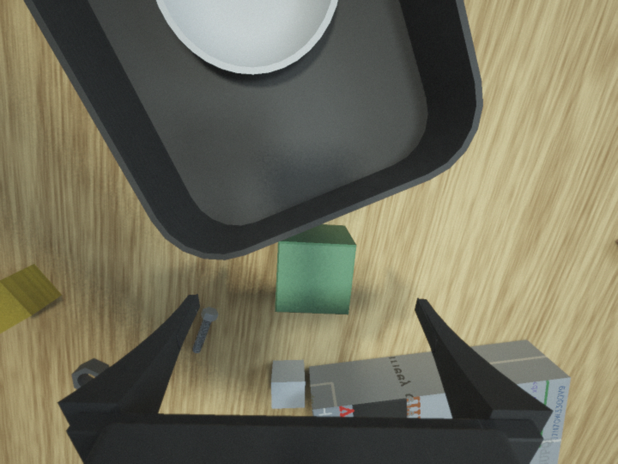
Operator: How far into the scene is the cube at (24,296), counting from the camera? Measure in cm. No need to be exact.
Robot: 19 centimeters
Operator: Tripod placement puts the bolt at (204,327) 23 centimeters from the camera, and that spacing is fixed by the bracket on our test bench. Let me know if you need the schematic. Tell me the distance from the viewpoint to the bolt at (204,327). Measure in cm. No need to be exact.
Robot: 23 centimeters
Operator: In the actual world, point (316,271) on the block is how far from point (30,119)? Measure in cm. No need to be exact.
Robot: 19 centimeters
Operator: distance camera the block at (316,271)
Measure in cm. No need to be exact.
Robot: 18 centimeters
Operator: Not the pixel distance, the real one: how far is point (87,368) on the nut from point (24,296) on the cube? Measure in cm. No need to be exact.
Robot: 7 centimeters
